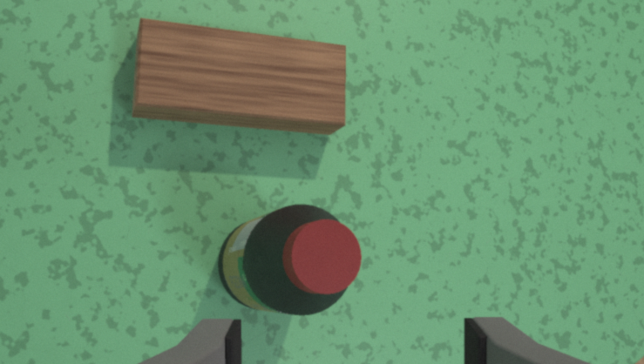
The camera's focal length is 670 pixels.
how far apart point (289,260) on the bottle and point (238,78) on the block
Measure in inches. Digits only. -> 4.9
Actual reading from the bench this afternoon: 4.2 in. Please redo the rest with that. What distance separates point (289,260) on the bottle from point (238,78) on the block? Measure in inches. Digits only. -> 4.2
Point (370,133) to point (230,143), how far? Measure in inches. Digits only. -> 2.9
